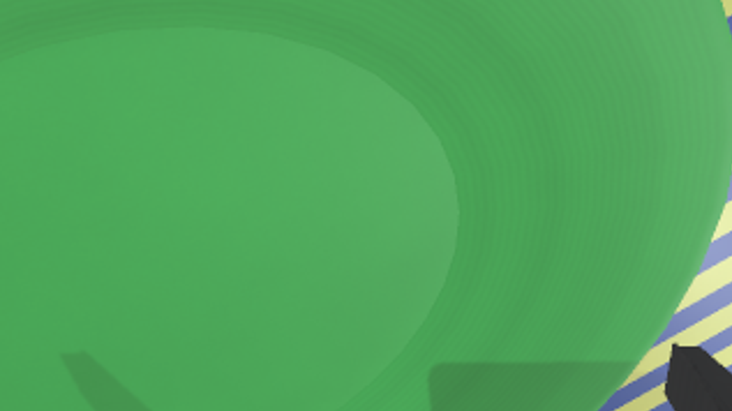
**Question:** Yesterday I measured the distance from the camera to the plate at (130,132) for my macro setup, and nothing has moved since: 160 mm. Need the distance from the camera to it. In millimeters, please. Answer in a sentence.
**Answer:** It's 160 mm.

